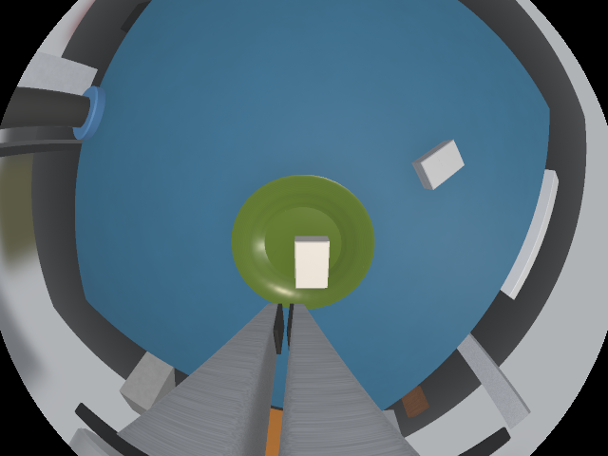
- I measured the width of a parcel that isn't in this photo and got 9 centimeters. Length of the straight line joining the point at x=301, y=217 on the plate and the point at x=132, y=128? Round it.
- I'd say 25 centimeters.
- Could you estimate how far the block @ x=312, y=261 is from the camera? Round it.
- Estimated at 18 centimeters.
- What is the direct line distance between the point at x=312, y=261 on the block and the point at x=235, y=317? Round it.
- ~14 centimeters
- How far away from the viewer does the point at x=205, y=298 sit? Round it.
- Maybe 22 centimeters.
